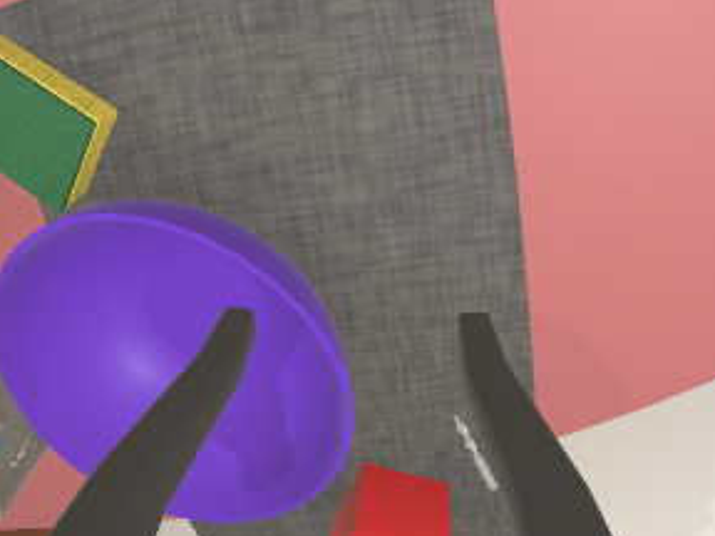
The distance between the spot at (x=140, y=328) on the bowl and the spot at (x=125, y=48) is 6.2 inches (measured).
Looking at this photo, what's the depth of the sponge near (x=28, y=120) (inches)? 10.2 inches
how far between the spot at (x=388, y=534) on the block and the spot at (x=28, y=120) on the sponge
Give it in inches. 11.5 inches
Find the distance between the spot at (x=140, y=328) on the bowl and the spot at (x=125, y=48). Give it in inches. 6.2 inches
